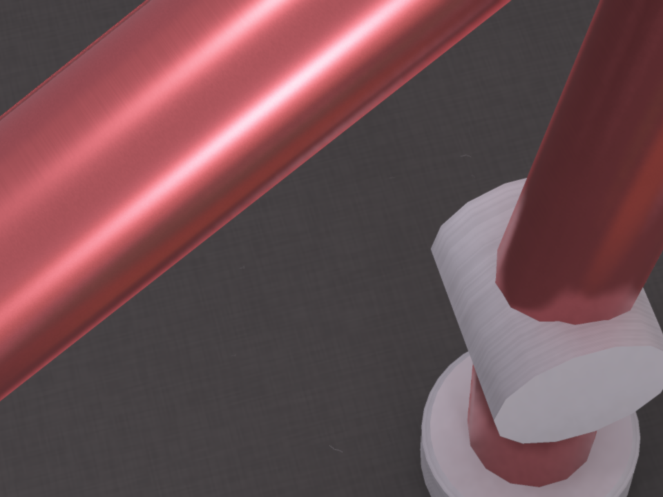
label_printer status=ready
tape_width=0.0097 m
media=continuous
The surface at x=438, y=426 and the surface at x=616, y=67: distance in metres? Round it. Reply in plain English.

The 3D distance between the surface at x=438, y=426 and the surface at x=616, y=67 comes to 0.31 m.

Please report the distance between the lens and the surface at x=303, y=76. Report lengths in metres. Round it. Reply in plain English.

The depth of the surface at x=303, y=76 is 0.52 m.

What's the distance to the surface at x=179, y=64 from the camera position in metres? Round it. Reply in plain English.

Along the camera's viewing axis, the surface at x=179, y=64 is 0.52 m out.

